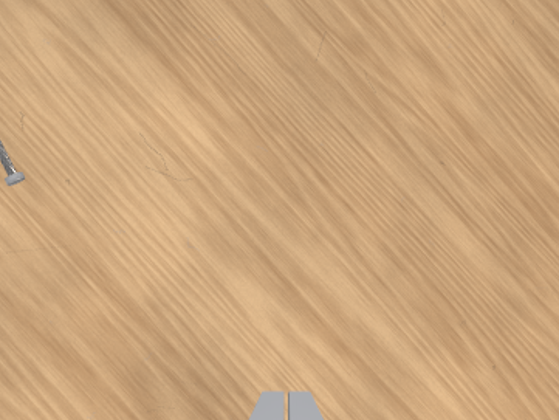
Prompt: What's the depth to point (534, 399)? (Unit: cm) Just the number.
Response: 20.1

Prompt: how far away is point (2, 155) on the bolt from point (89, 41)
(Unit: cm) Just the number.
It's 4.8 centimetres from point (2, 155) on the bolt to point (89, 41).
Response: 4.8

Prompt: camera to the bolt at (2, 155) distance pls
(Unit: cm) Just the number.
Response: 17.2

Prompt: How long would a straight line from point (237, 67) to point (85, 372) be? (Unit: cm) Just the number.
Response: 11.4

